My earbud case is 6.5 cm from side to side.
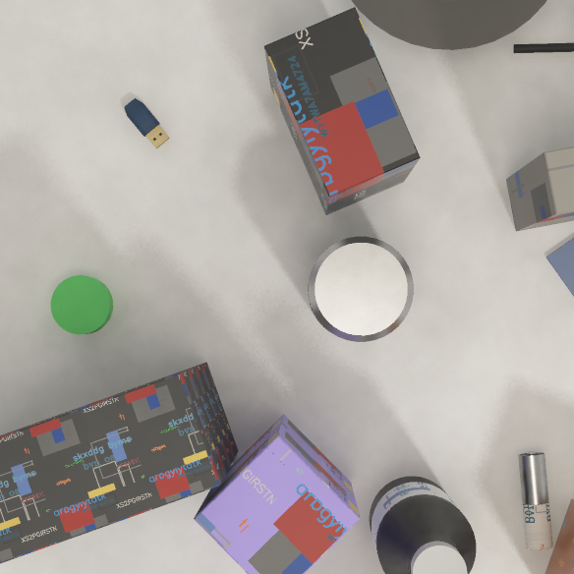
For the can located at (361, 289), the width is 6.5 cm.
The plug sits 108.8 cm from the camera.
